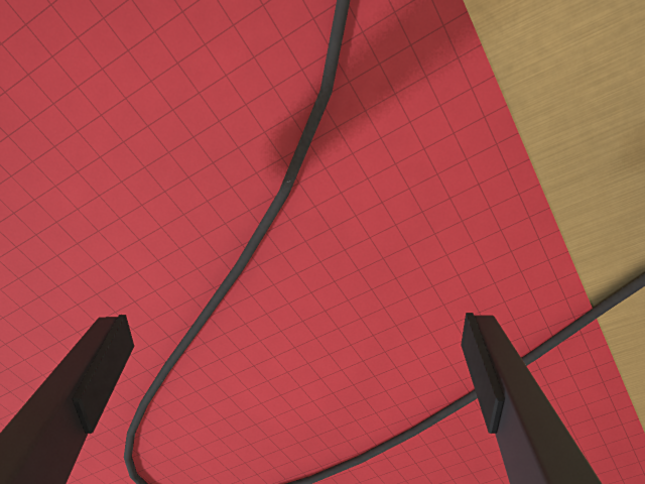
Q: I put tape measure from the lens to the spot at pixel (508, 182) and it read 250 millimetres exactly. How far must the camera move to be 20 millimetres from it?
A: 230 millimetres
